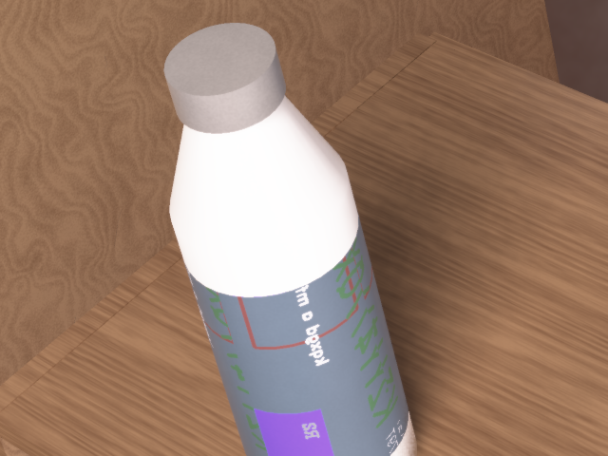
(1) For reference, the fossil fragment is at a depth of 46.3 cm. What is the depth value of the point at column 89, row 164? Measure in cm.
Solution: 135.3 cm
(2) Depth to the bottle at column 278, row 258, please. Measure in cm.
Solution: 71.6 cm
